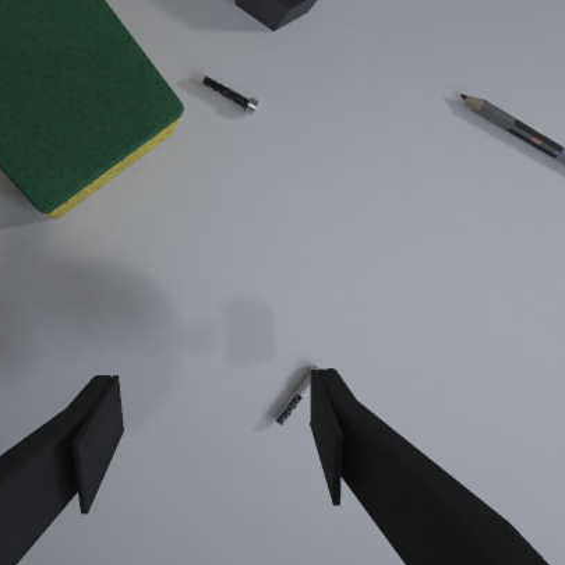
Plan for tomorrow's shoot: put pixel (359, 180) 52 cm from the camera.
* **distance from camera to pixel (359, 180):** 23 cm
